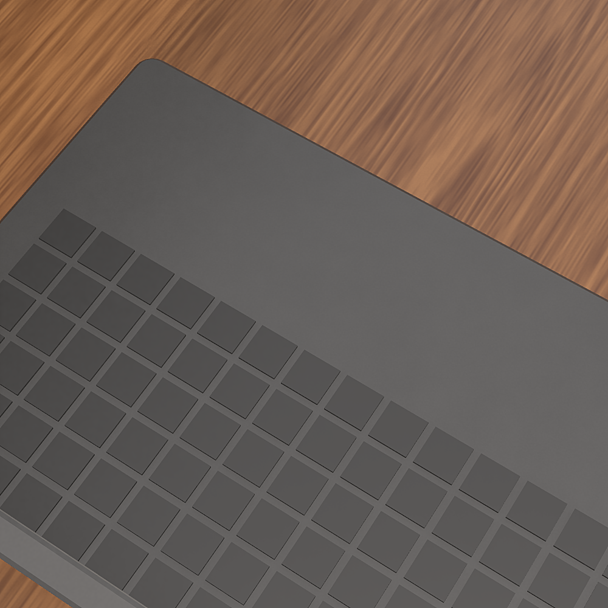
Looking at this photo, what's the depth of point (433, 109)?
0.558 m
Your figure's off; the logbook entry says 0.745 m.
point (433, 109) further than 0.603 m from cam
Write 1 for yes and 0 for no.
1
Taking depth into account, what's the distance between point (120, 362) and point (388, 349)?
0.134 m
